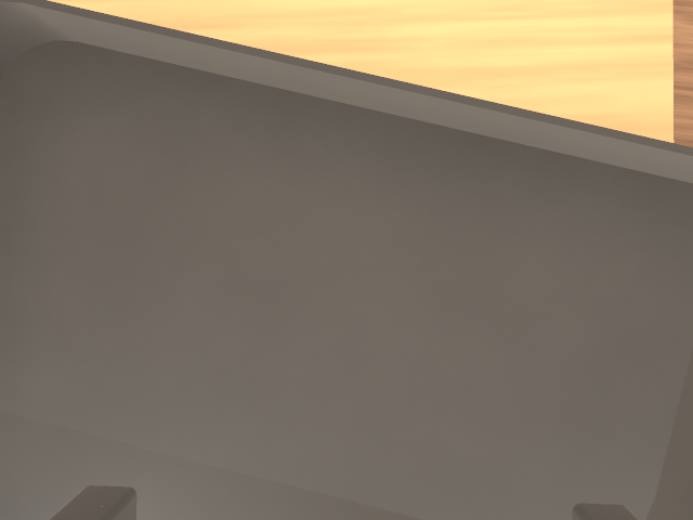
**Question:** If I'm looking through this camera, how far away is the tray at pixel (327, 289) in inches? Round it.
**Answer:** Approx. 9 inches

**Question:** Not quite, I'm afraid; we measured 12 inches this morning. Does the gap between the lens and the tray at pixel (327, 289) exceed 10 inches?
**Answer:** Yes

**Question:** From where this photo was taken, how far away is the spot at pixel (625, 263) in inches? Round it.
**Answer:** Approx. 12 inches

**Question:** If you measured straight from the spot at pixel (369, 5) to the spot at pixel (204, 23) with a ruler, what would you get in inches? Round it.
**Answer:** Approx. 3 inches

